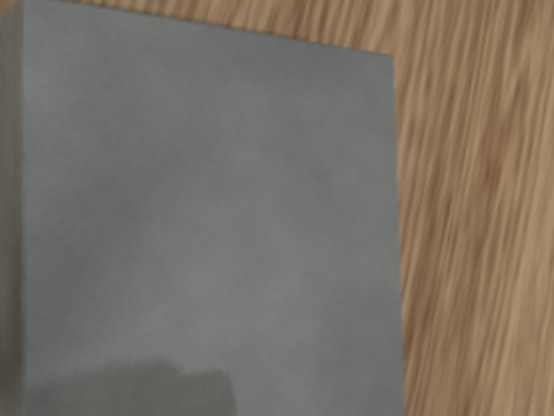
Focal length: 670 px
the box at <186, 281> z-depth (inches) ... 6.6
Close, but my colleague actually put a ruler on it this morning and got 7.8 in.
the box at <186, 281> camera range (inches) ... 7.8
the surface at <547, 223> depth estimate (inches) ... 14.9
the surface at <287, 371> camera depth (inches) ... 8.7
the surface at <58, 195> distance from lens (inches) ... 6.9
